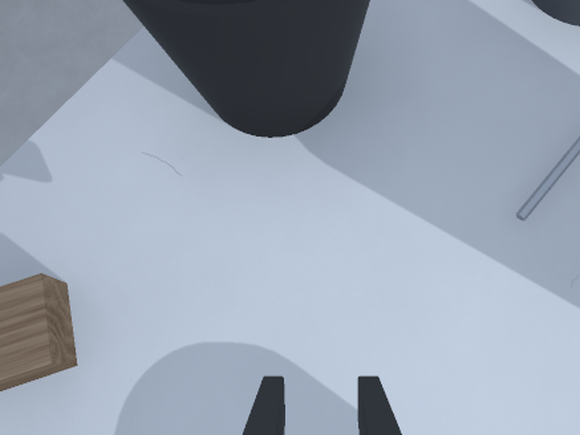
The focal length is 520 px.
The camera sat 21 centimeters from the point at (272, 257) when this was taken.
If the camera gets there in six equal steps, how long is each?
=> 3.5 centimeters
